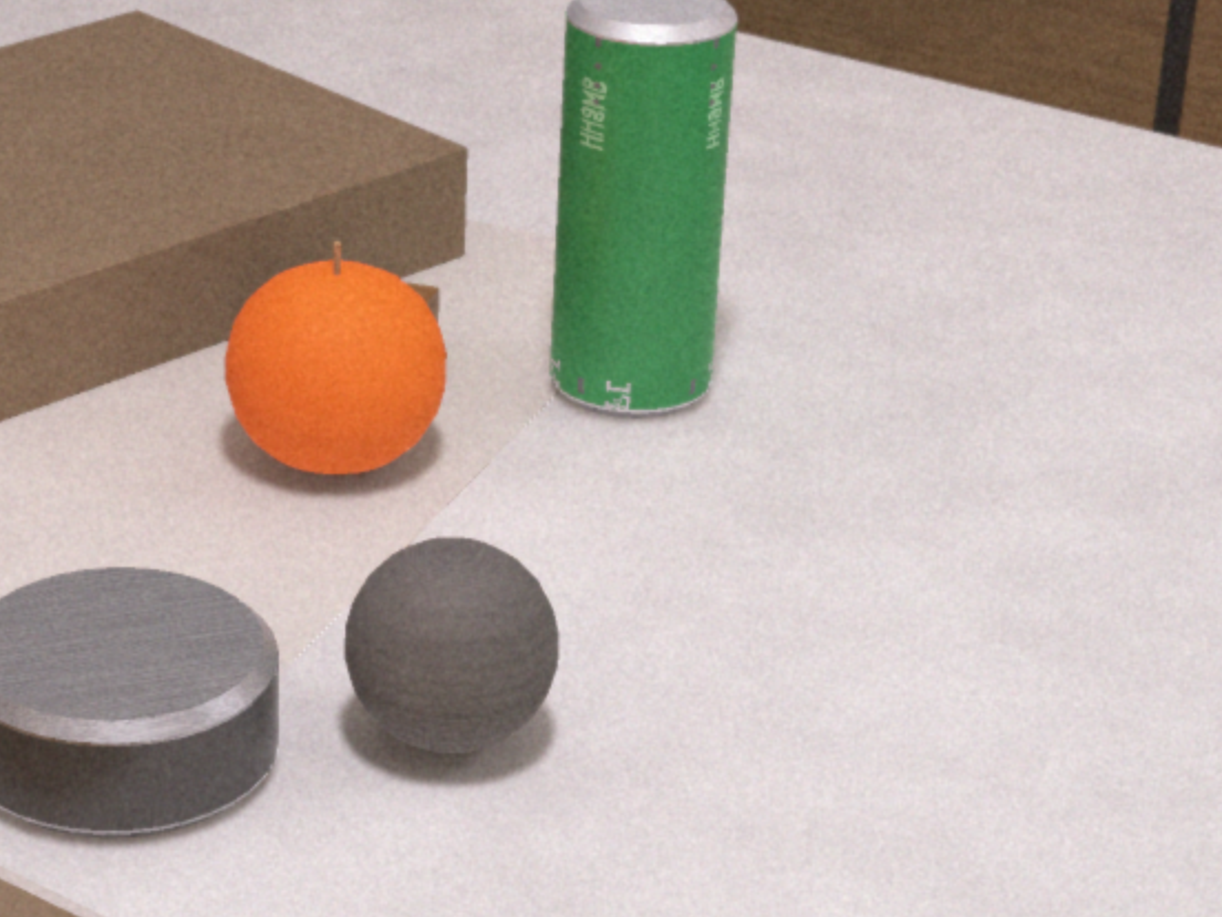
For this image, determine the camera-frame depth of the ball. 78.6cm.
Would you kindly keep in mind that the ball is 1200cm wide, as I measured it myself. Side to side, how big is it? About 5.5cm, going by the photo. Is 1200cm a typo?
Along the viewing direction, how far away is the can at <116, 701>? 77.6cm.
